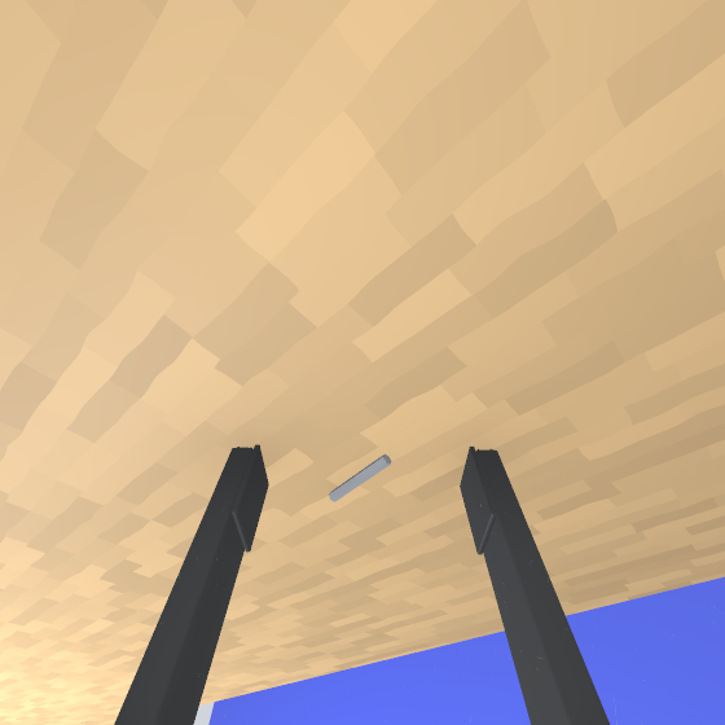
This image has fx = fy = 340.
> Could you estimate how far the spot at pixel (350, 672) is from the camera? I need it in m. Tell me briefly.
Around 0.616 m.
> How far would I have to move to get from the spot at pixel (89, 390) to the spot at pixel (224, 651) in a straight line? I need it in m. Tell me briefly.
Somewhere around 0.262 m.
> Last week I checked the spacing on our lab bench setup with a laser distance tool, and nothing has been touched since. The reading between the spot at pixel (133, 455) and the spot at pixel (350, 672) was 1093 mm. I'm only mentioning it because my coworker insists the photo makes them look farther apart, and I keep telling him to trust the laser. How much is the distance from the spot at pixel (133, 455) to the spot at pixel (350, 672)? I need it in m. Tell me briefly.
According to the information above, 1.093 m.
